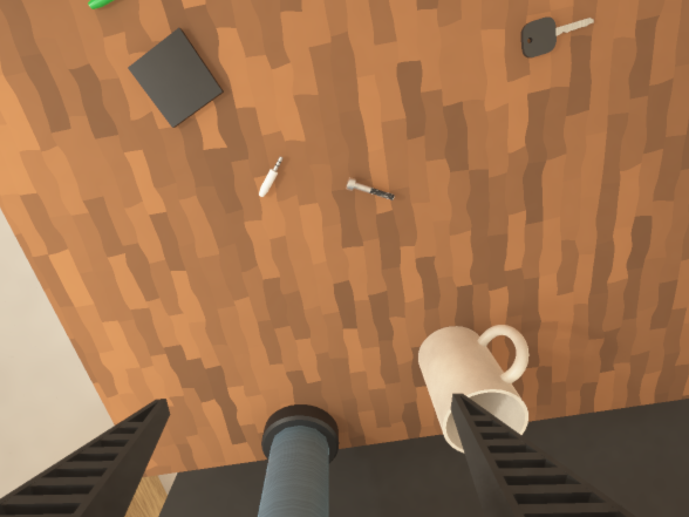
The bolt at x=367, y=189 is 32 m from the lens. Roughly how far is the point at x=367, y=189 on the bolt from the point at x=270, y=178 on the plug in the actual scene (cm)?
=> 8.6 centimetres
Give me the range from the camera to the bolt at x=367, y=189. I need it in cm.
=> It looks closer to 32 centimetres, so I'd double-check that 32 m.
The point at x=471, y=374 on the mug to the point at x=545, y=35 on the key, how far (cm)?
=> 28.3 centimetres
